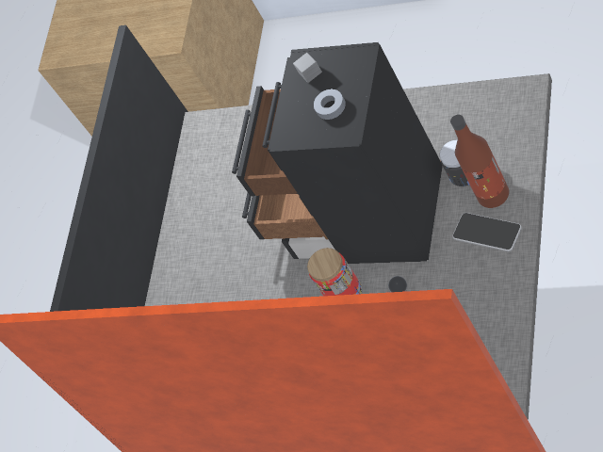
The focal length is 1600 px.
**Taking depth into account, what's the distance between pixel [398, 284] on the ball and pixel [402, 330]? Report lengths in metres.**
0.58

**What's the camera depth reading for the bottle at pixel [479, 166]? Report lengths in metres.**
3.52

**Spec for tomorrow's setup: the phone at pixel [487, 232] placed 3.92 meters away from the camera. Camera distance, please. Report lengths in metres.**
3.61

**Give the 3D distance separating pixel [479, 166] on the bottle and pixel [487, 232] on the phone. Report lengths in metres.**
0.18

